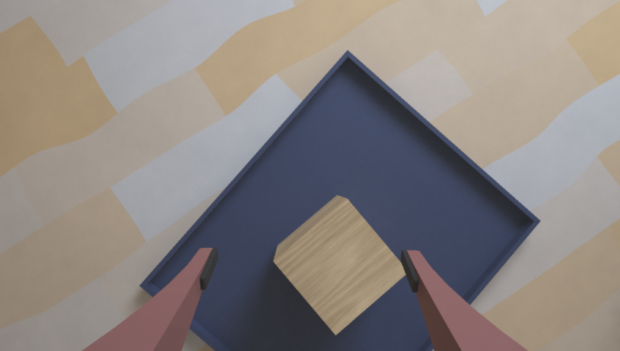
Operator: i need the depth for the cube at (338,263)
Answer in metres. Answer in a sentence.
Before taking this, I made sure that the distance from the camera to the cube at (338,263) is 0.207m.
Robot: The depth of the cube at (338,263) is 0.207m.
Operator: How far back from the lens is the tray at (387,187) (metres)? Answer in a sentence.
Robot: The z-distance from the camera to the tray at (387,187) is 0.261m.
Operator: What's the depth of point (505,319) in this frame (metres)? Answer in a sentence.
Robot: The depth of point (505,319) is 0.266m.
